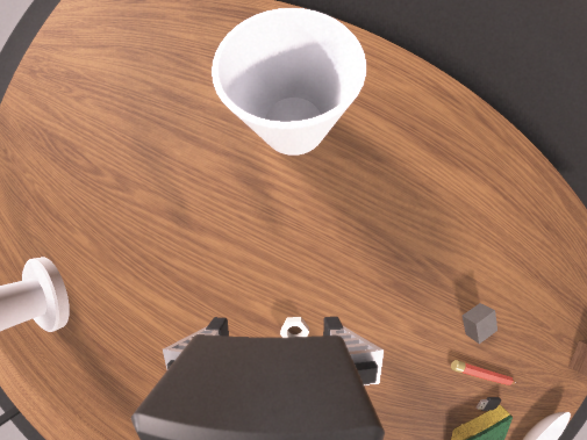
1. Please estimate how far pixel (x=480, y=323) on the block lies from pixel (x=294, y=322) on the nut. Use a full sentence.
Taking depth into account, pixel (x=480, y=323) on the block and pixel (x=294, y=322) on the nut are 0.159 meters apart.
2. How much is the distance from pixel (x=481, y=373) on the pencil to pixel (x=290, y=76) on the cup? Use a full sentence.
Measured point to point, pixel (x=481, y=373) on the pencil and pixel (x=290, y=76) on the cup are 0.322 meters apart.
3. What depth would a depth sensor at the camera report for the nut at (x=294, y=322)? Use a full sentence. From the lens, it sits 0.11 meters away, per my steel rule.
The z-distance from the camera to the nut at (x=294, y=322) is 0.11 meters.
